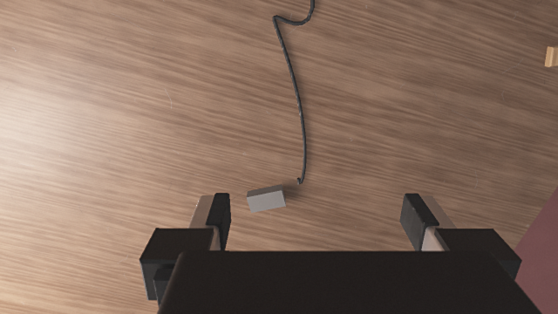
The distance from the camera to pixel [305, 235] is 17.4 inches.
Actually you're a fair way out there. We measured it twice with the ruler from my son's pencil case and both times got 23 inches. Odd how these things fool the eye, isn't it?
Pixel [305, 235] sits 23 inches from the camera.
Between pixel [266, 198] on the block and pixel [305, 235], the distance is 4.1 inches.
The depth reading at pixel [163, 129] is 20.1 inches.
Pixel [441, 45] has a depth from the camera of 18 inches.
